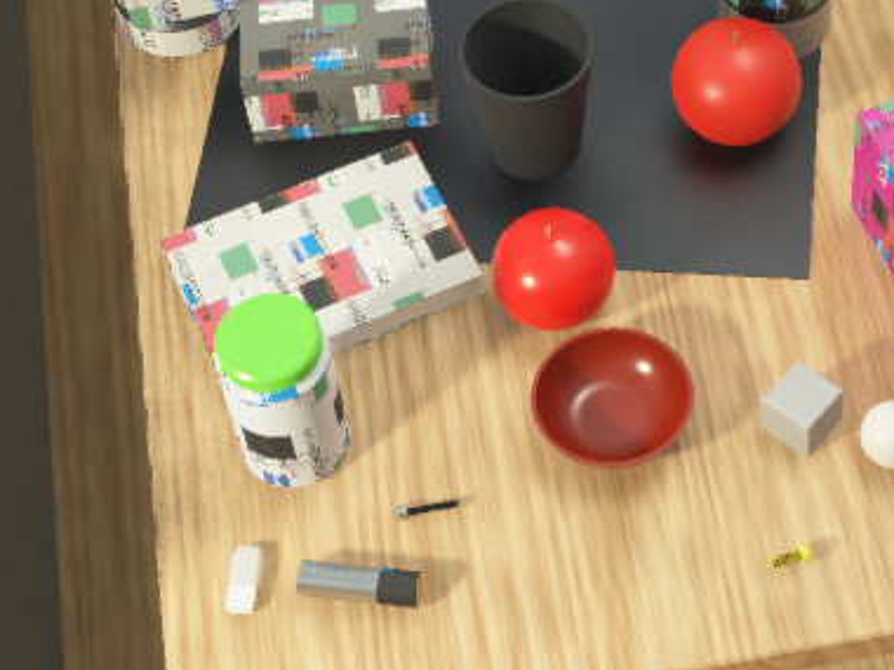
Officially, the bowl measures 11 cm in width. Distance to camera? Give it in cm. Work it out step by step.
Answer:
Actual span = 11.0 cm (given)
Edges: (532, 397), (692, 397)
Span in the image = 692 - 532 = 160 px
Focal length ≈ 2540 px
Depth = focal length · actual span / span in the image = 2540 · 11.0 / 160 = 174.6 cm
